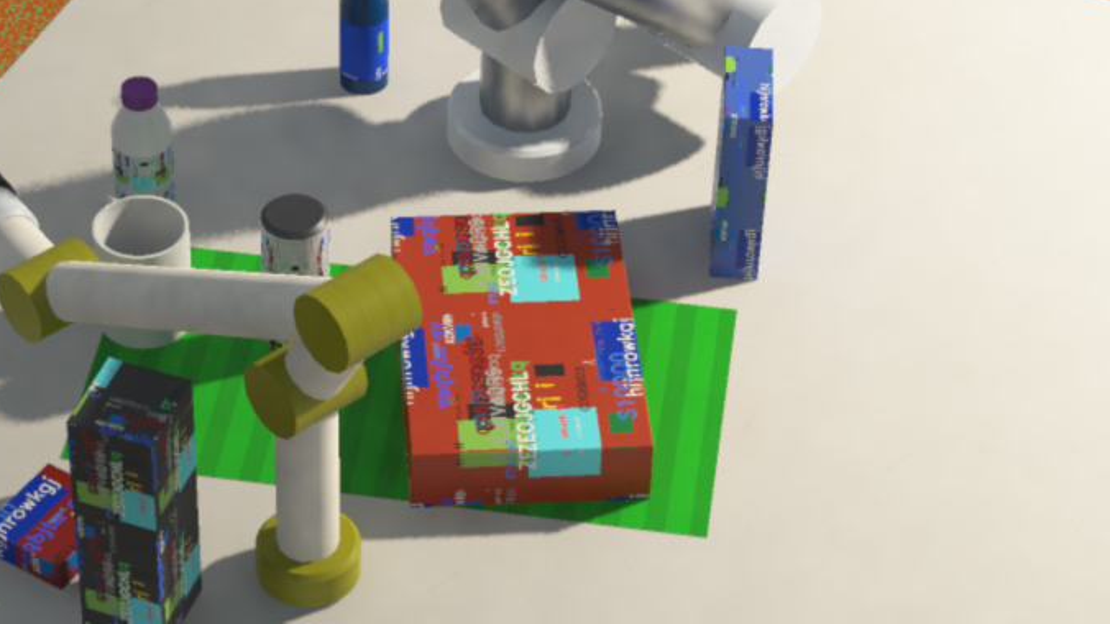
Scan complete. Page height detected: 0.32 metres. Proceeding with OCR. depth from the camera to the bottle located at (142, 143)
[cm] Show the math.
True size ~ 10.1 cm
Edges: (138, 76), (144, 194)
Size in pixels = sqrt((144 - 138)**2 + (194 - 76)**2) = 118 px
Focal length ~ 3390 px
Distance from the camera = focal length * true size / size in pixels = 3390 * 10.1 / 118 = 290.2 cm
